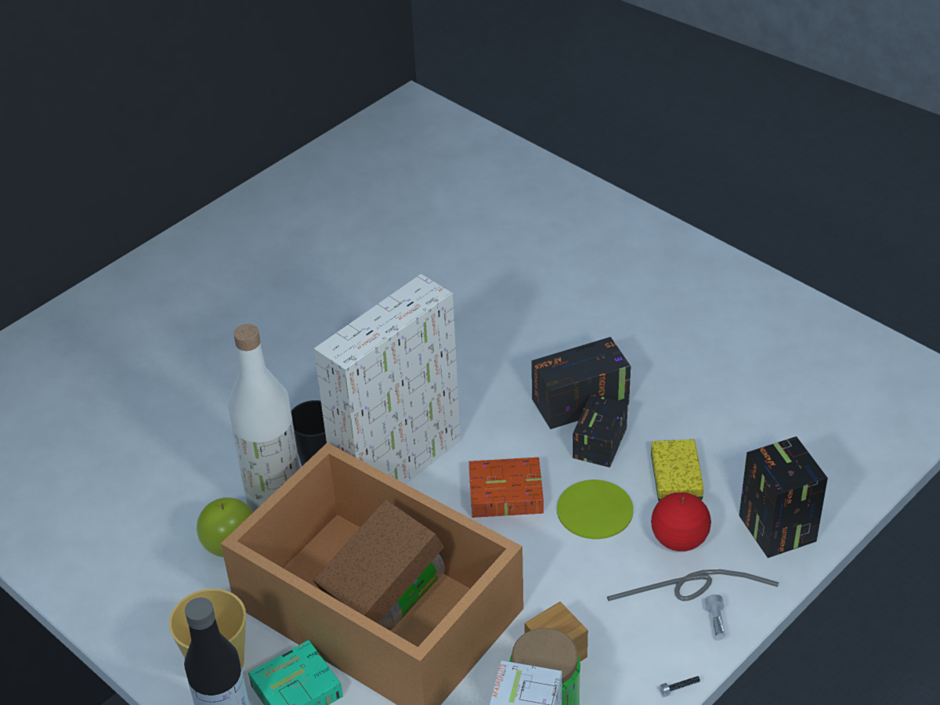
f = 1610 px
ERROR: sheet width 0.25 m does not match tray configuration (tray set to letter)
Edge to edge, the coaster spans 0.1 m.
